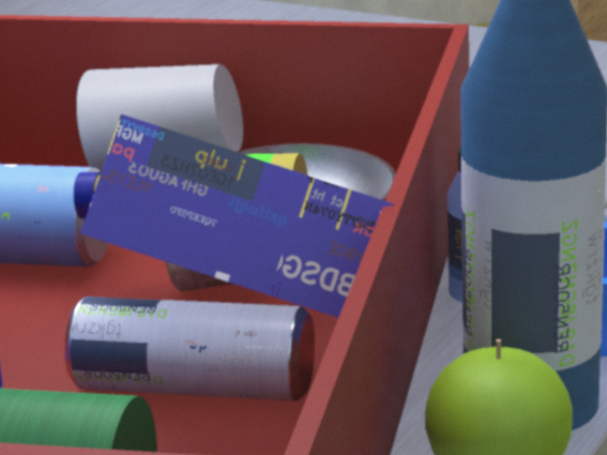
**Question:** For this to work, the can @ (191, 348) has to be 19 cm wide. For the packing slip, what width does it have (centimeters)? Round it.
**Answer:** Maybe 5 cm.

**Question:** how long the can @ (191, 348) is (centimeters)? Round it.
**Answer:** Around 14 cm, longest side.

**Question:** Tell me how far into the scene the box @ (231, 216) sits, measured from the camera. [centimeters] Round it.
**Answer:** It's about 87 cm away.

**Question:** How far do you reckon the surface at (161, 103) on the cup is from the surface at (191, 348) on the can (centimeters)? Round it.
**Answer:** Looks like 29 cm.

